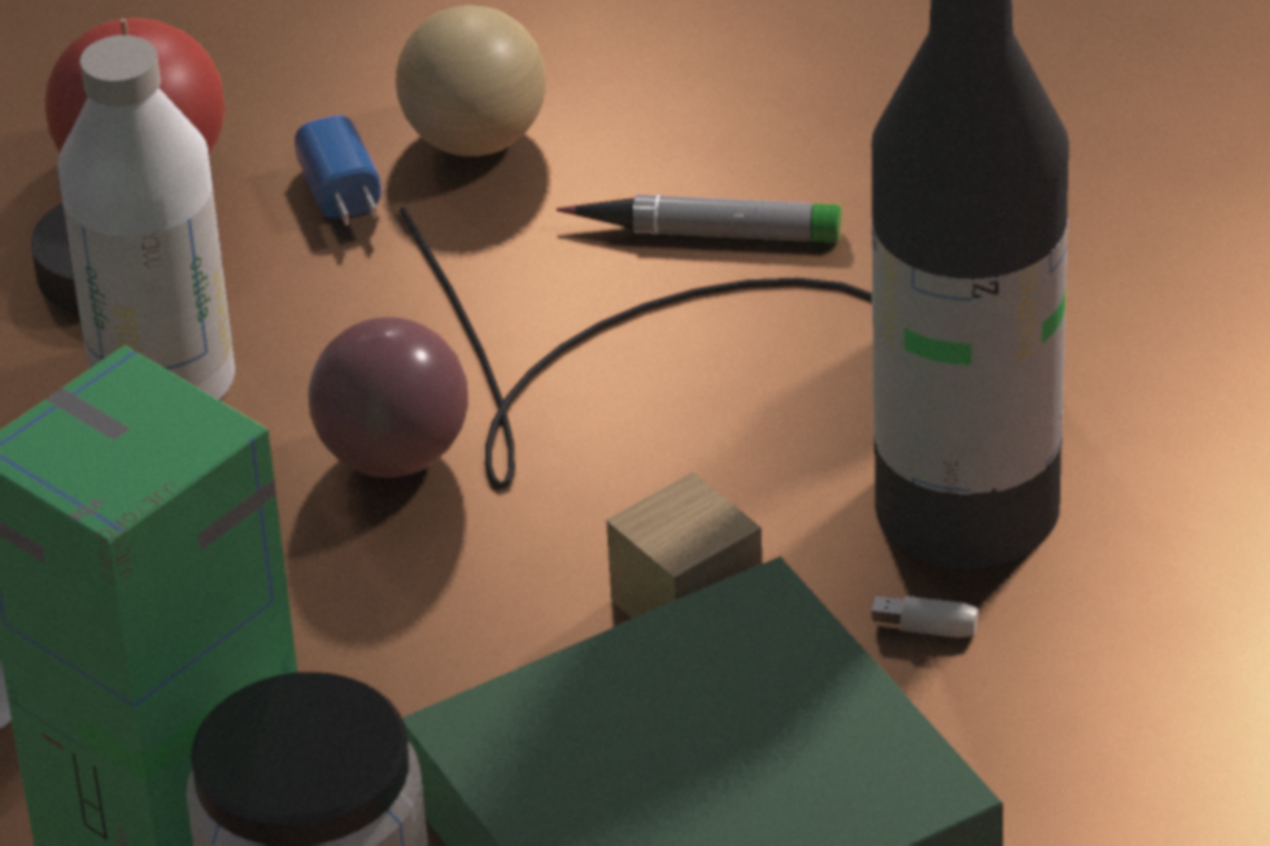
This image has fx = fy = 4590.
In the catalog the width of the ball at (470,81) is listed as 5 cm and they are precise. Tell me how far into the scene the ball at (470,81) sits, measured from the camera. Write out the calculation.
Physical size = 5.0 cm (as stated)
Edge pixels: (395, 81), (545, 81)
Size in pixels = 545 - 395 = 150 px
Distance = focal length × physical size / size in pixels = 4590 × 5.0 / 150 = 153.0 cm
